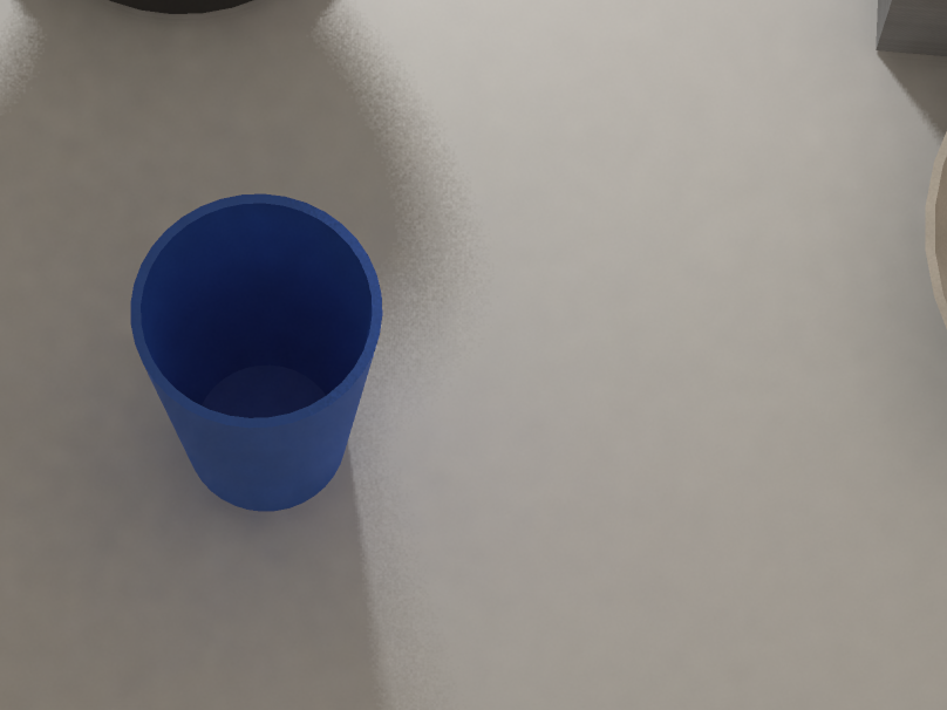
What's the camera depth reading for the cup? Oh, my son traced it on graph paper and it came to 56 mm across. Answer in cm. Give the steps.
True size ≈ 5.6 cm (given)
Edges: (130, 312), (365, 382)
Size in the image = √((365 - 130)² + (382 - 312)²) = 245 px
Focal length ≈ 3320 px
Depth = focal length · true size / size in the image = 3320 · 5.6 / 245 = 75.9 cm
